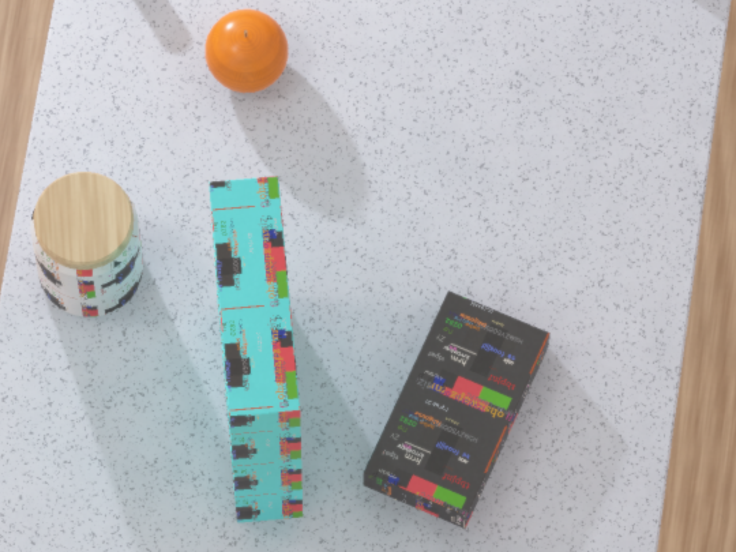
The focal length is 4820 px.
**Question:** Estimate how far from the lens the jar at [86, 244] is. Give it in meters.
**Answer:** ~3.82 m.

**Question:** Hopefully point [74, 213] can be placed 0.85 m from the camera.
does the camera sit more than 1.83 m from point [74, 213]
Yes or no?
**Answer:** Yes.

